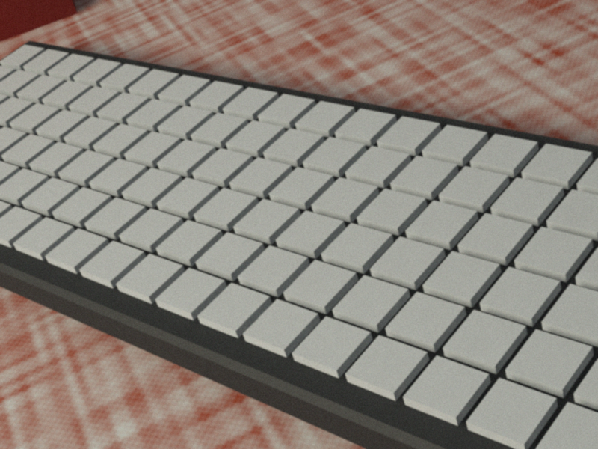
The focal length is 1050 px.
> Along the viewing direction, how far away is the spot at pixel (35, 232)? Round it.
about 0.38 m
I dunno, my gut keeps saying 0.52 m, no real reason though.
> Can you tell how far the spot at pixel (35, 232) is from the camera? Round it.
about 0.38 m
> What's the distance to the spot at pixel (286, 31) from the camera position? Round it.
about 0.49 m
